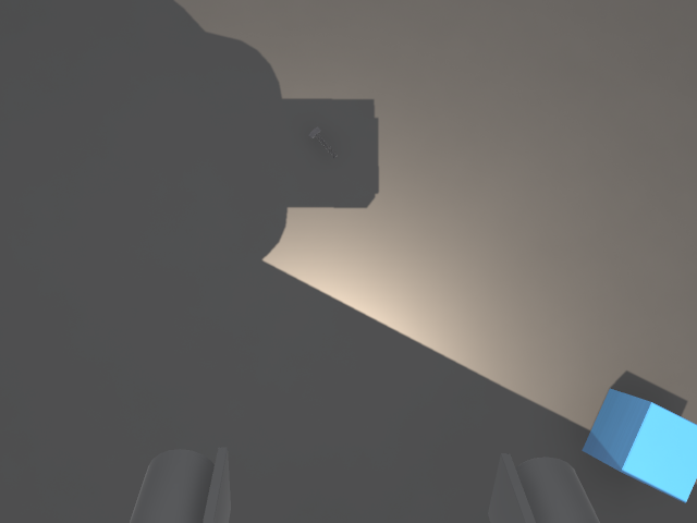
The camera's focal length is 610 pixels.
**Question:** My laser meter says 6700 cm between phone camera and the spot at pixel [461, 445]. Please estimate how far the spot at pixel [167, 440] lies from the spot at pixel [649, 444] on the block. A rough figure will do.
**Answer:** The distance is about 26 cm.

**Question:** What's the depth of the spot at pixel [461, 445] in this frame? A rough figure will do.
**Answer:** About 36 cm, going by the photo. Is 6700 cm a typo?

